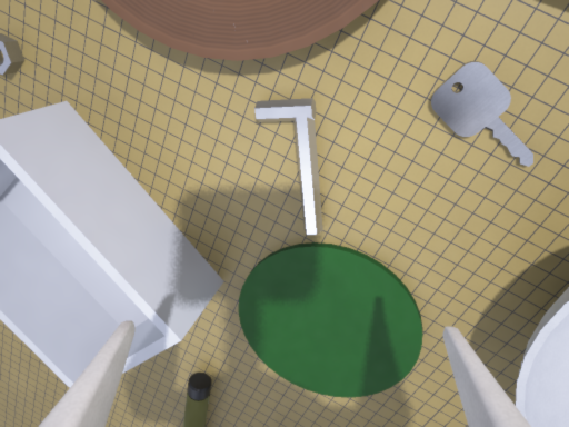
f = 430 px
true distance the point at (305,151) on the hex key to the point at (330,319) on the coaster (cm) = 9.1
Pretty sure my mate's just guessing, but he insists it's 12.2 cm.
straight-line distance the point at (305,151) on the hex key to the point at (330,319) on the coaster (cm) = 9.1
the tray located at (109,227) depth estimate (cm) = 19.8
